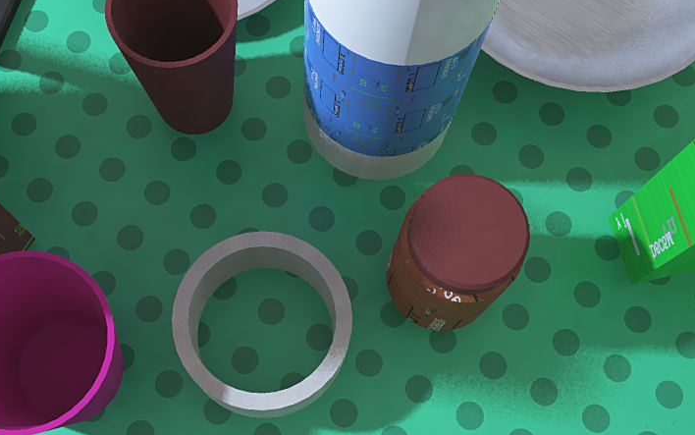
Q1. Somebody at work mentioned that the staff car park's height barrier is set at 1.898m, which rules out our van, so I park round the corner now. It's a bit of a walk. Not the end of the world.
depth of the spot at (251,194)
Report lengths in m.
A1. 0.554m

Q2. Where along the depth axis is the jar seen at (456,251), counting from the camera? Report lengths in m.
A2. 0.441m

